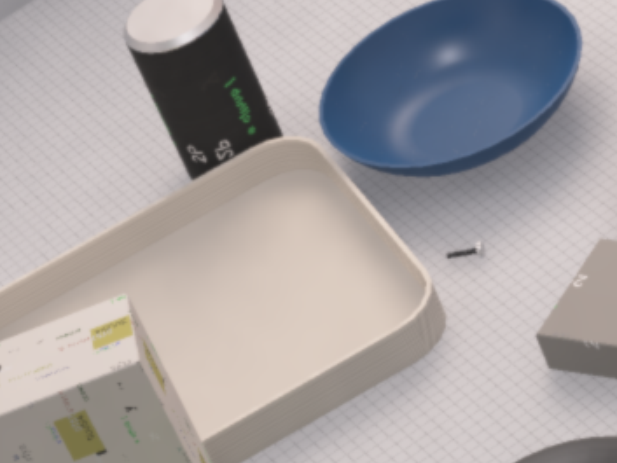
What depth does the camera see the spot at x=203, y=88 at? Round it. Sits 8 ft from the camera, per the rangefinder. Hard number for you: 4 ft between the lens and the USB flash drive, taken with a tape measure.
8 ft from the camera.
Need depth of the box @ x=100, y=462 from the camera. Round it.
7 ft.
